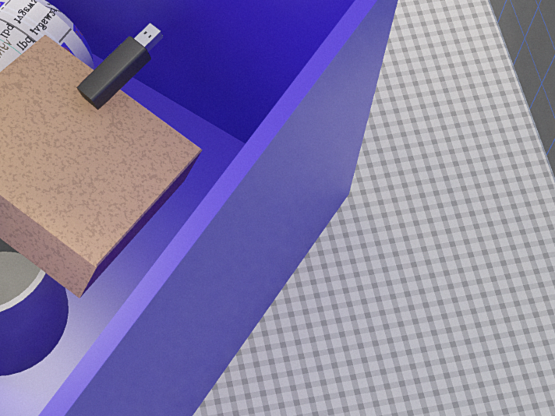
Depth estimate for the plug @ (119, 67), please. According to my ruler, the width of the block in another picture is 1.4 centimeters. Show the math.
Physical span ≈ 1.6 cm
Edges: (111, 53), (133, 76)
Span in pixels = √((133 - 111)² + (76 - 53)²) = 32 px
Focal length ≈ 1250 px
Distance from the camera = focal length · physical span / span in pixels = 1250 · 1.6 / 32 = 62.5 cm
